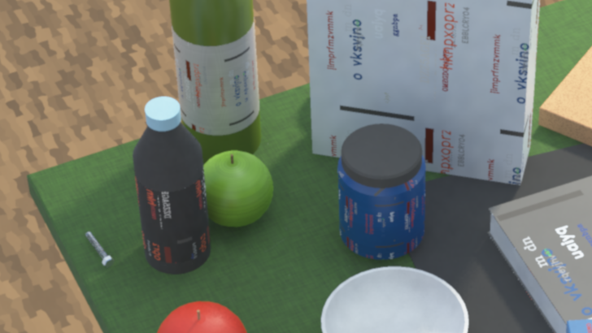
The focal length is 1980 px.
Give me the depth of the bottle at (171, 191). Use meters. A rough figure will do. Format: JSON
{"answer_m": 1.7}
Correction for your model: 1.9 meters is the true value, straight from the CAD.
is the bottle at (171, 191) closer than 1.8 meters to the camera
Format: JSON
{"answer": false}
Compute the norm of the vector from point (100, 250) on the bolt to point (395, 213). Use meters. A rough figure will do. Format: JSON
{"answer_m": 0.3}
